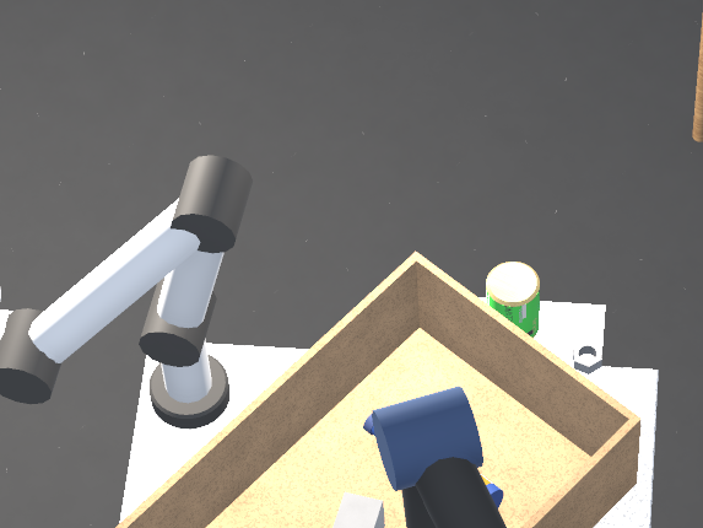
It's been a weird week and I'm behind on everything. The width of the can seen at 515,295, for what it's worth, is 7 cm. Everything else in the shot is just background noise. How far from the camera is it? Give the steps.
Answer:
Physical size ≈ 7.0 cm (your figure)
Edge pixels: (486, 299), (539, 299)
Apparent size = 539 − 486 = 53 px
Focal length ≈ 3020 px
Distance = focal length × physical size / apparent size = 3020 × 7.0 / 53 = 398.9 cm
